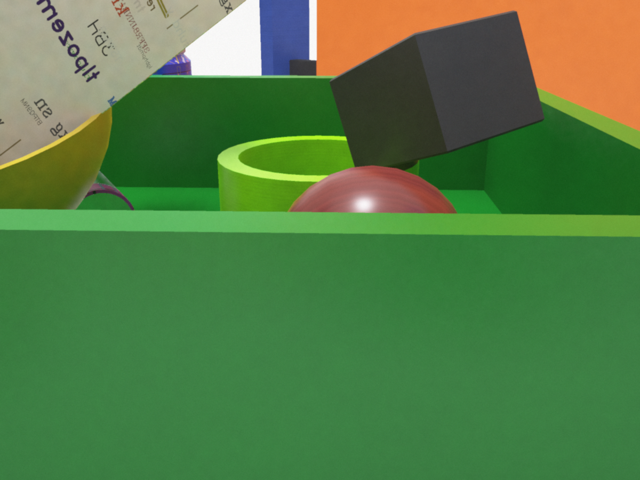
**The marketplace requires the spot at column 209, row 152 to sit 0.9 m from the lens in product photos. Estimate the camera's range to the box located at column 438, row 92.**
approx. 0.221 m

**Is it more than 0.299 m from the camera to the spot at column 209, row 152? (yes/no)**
yes

